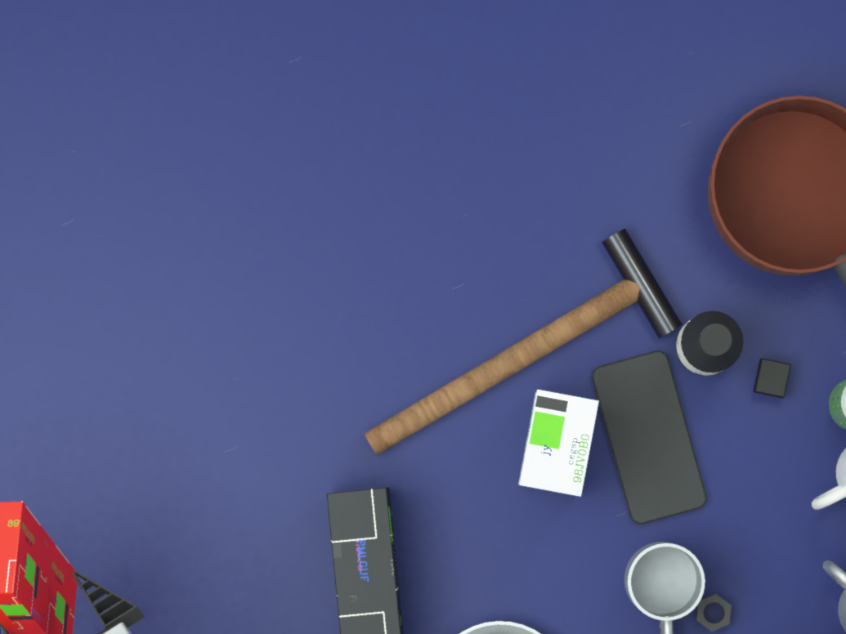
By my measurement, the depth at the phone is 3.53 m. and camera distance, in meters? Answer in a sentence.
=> The distance between the lens and the phone is 3.53 m.
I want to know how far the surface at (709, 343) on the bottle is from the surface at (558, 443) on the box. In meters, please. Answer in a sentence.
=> Taking depth into account, the surface at (709, 343) on the bottle and the surface at (558, 443) on the box are 0.17 m apart.
